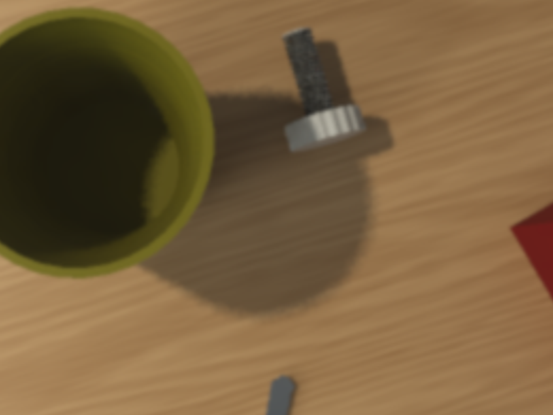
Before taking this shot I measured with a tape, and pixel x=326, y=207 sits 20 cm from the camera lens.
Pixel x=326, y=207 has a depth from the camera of 20 cm.
